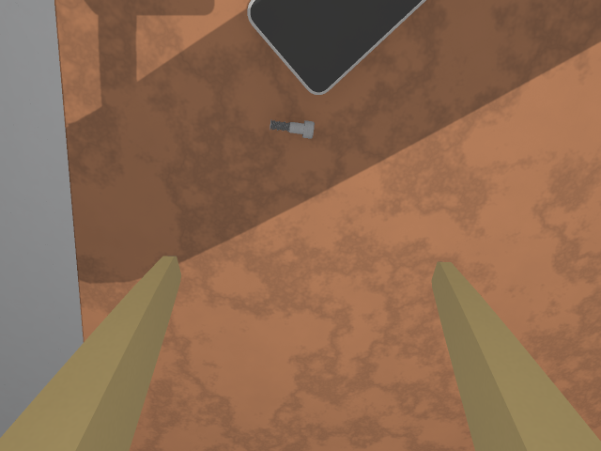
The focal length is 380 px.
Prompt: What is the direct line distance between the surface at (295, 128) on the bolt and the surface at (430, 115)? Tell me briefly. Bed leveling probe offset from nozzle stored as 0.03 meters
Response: Somewhere around 0.1 meters.

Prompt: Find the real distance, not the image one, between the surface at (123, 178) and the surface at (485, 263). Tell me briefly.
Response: Roughly 0.32 meters in a straight line.

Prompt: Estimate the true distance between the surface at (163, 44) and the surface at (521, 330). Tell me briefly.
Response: ~0.41 meters

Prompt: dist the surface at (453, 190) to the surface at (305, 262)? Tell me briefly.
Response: Just about 0.14 meters.

